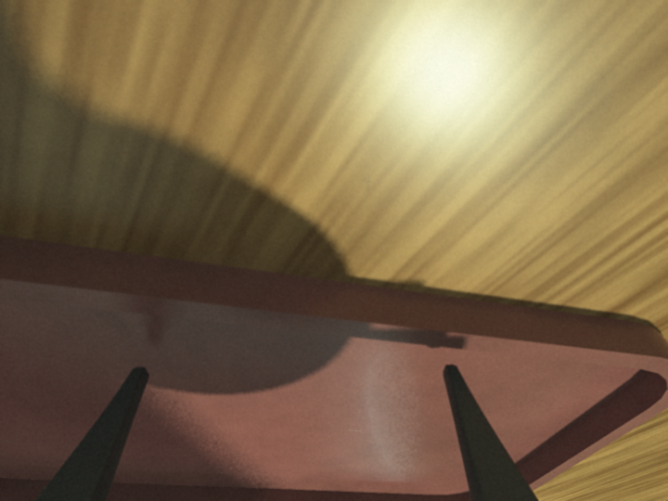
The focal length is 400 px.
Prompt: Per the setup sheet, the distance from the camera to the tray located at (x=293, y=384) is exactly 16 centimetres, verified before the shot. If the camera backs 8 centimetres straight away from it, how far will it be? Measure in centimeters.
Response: 24 centimetres

